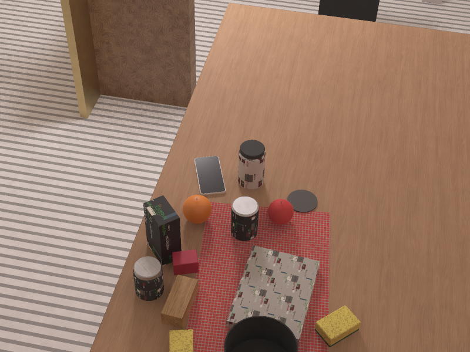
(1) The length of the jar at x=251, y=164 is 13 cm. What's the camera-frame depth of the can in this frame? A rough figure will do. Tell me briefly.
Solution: The depth of the can is 169 cm.
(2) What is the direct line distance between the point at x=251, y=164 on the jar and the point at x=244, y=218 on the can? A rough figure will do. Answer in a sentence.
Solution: In the real scene, the point at x=251, y=164 on the jar and the point at x=244, y=218 on the can are separated by 17 cm, point to point.
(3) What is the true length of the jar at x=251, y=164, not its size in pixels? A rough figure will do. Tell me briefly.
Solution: Along its longest axis, the jar at x=251, y=164 measures 13 cm.
